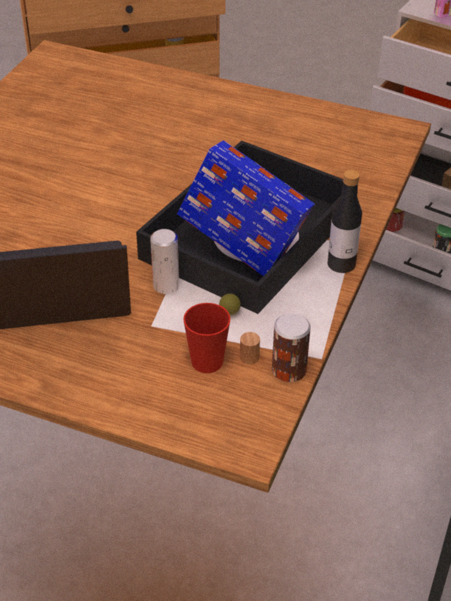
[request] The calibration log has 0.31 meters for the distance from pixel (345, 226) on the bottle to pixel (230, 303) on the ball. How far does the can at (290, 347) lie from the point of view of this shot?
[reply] 2.02 meters
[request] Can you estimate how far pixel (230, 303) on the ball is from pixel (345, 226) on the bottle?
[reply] 0.31 meters
